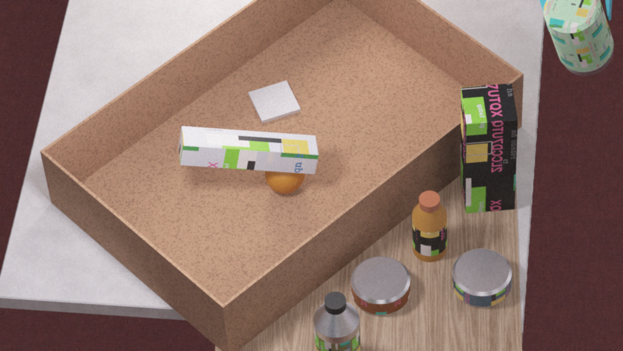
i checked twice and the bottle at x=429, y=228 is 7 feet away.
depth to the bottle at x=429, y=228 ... 7 feet
